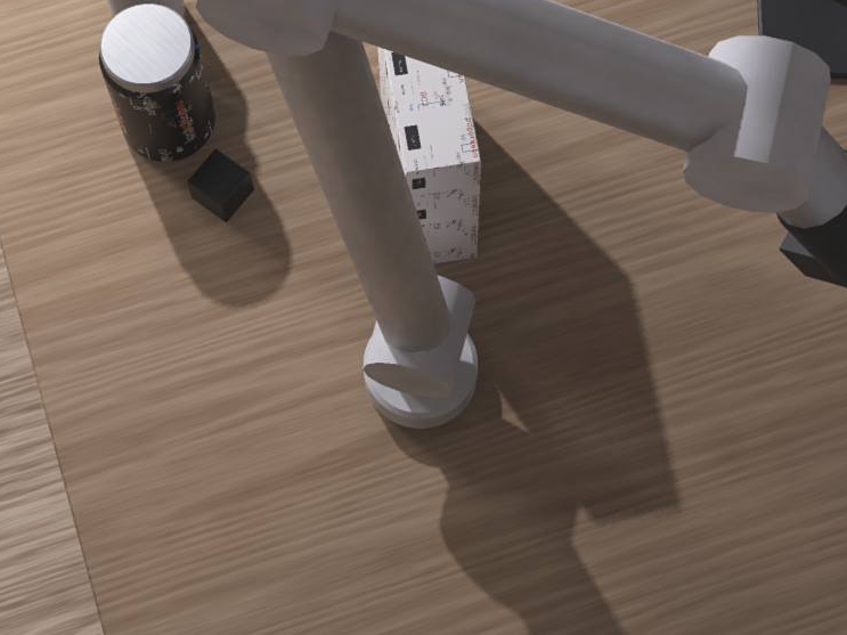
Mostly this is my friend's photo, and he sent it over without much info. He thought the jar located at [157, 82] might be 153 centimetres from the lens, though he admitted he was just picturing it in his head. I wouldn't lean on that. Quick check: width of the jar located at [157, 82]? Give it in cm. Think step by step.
Depth ≈ 163.9 cm
Endpoints: (110, 98), (203, 67)
Size in pixels = √((203 − 110)² + (98 − 67)²) = 98 px
Focal length ≈ 2020 px
True size = depth × size in pixels / focal length = 163.9 × 98 / 2020 = 8.0 cm
